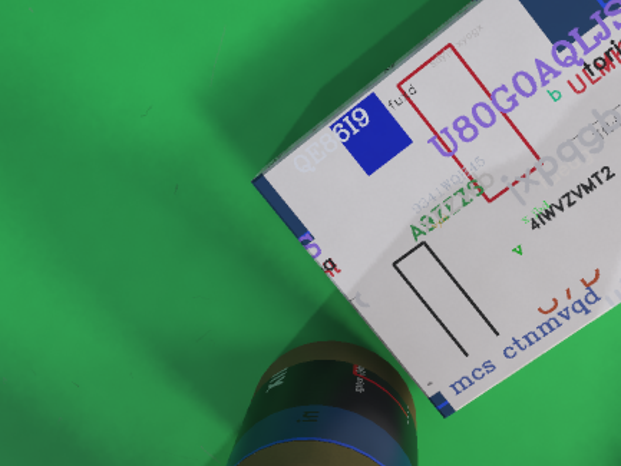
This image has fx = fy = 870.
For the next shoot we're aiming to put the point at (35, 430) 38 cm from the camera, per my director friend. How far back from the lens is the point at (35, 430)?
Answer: 28.4 cm
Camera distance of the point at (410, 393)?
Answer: 26.7 cm
